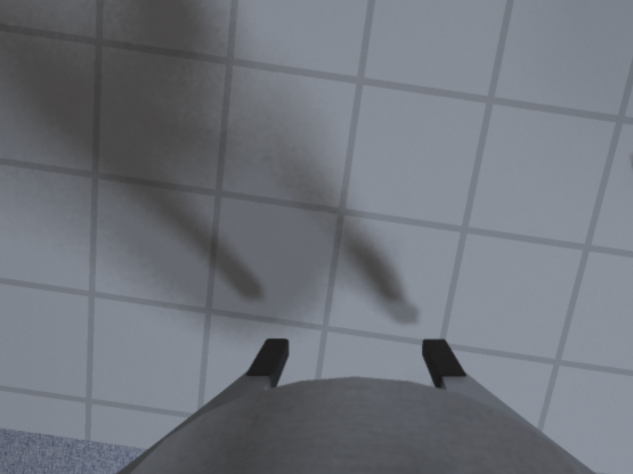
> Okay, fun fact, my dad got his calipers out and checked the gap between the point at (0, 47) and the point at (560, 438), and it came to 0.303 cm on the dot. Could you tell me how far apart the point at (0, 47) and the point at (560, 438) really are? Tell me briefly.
I think there's been a mix-up: it looks like 0.303 m, not 0.303 cm.
